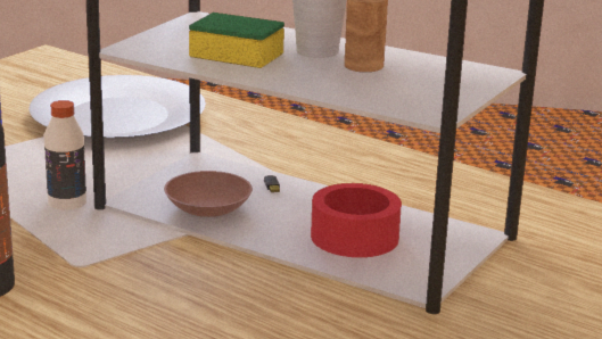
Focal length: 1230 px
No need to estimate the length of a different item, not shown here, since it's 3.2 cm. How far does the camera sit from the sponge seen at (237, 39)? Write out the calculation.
True size ≈ 11.1 cm
Edge pixels: (189, 33), (284, 46)
Size in pixels = √((284 − 189)² + (46 − 33)²) = 96 px
Distance from the camera = focal length × true size ÷ size in pixels = 1230 × 11.1 ÷ 96 = 142.2 cm
